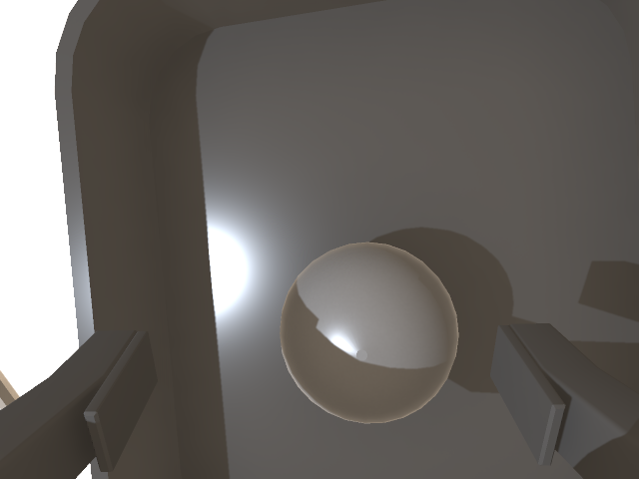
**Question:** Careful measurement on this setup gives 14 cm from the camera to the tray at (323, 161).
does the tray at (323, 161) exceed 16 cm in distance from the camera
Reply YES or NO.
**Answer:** NO

